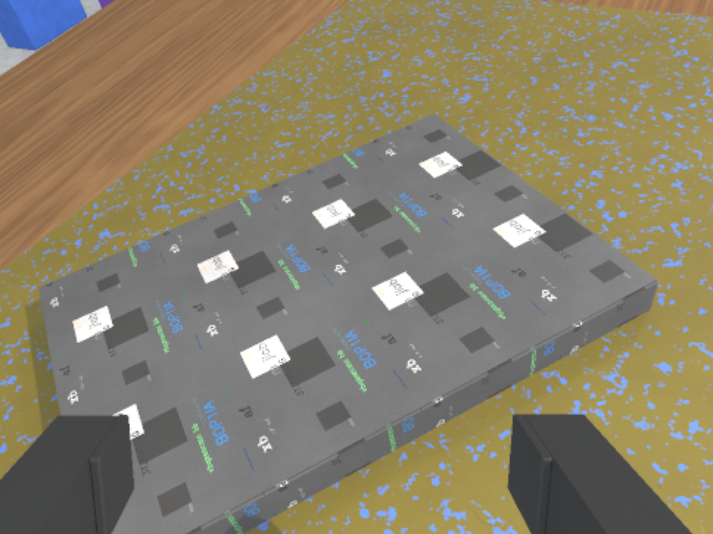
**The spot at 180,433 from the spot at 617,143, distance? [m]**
0.272 meters

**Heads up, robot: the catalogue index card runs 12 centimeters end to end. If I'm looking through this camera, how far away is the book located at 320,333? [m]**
0.257 meters

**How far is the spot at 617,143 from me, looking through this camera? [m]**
0.344 meters

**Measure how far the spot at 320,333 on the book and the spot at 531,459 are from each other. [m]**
0.144 meters

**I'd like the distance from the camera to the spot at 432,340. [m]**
0.246 meters

